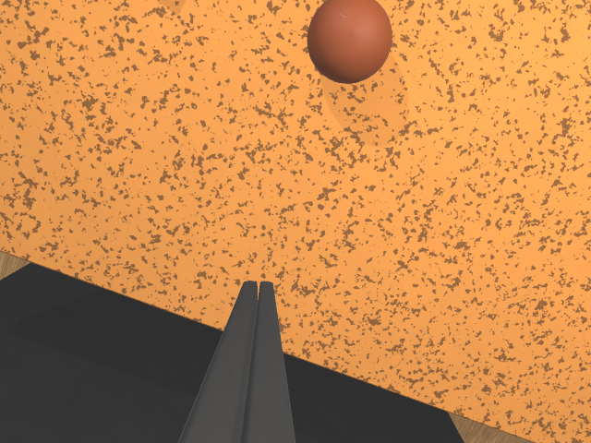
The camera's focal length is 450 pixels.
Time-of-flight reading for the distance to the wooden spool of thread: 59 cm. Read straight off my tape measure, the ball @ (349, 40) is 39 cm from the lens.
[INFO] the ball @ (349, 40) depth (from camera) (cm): 39
